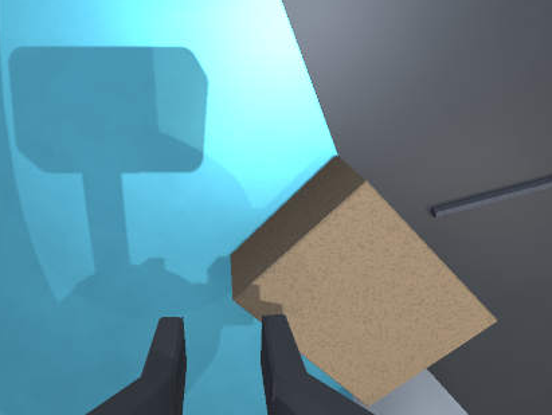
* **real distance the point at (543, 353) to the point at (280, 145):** 20.3 cm
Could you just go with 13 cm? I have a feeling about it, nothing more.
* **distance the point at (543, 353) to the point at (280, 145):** 20.3 cm
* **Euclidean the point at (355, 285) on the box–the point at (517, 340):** 14 cm
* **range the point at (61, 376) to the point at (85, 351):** 2.6 cm
